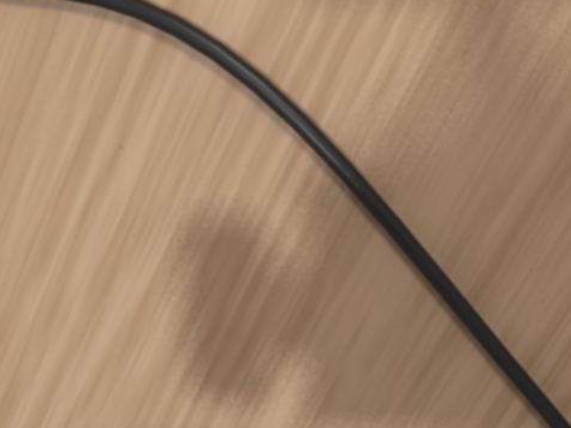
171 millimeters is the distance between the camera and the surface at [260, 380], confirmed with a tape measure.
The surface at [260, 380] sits 171 millimeters from the camera.
